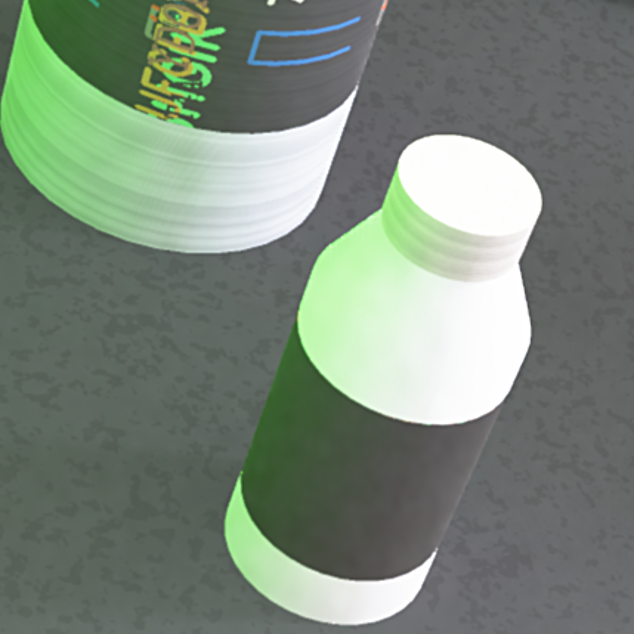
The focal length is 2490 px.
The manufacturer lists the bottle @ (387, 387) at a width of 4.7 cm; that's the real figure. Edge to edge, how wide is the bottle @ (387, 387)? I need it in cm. 4.7 cm.
